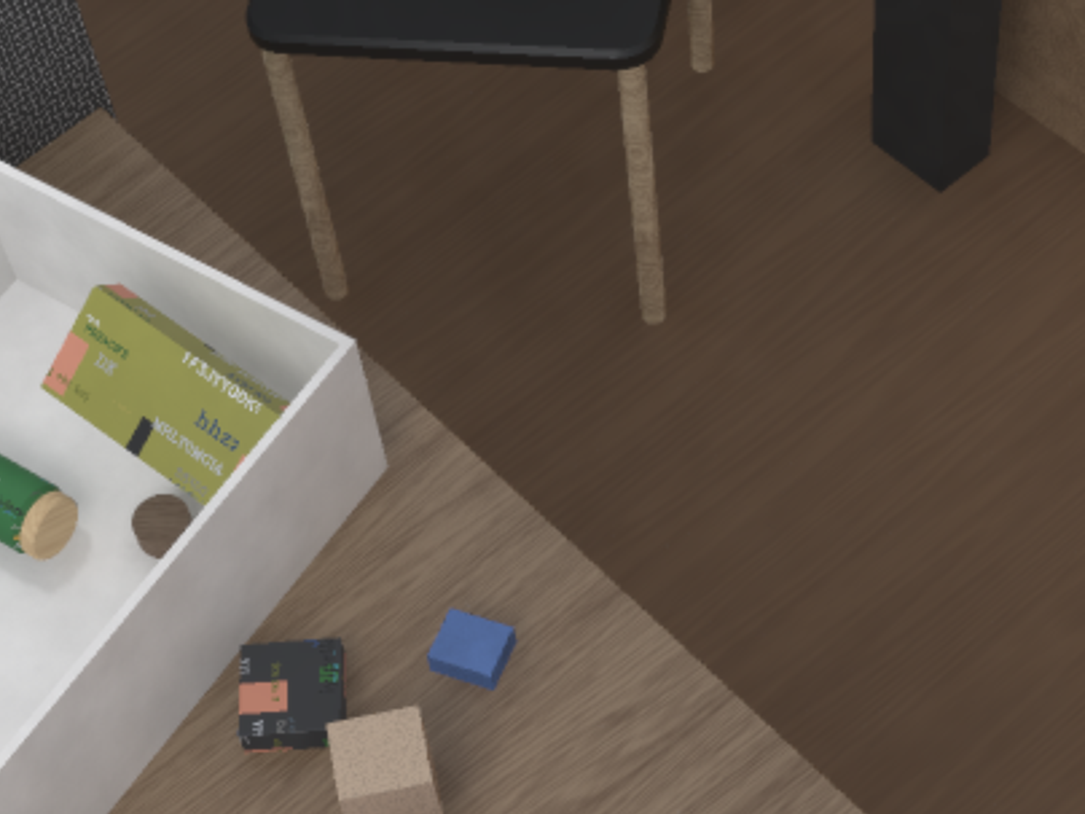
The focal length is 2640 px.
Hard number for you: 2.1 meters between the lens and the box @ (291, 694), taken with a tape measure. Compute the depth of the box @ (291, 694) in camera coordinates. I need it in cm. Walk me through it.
Distance from the camera = 210.0 cm (your figure)
There's nothing to calculate: the depth is 210.0 cm.
